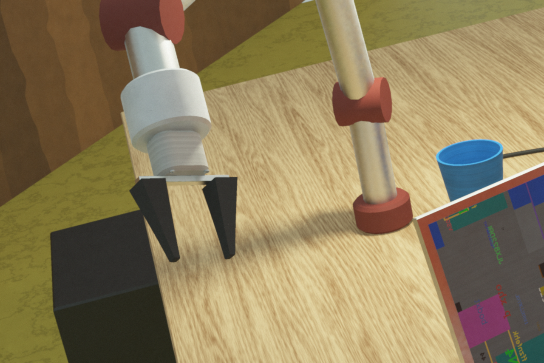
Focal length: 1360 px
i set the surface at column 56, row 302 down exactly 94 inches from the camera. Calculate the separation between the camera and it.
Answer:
94 inches, going by the figure you gave.
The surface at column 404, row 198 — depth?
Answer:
65.2 inches.
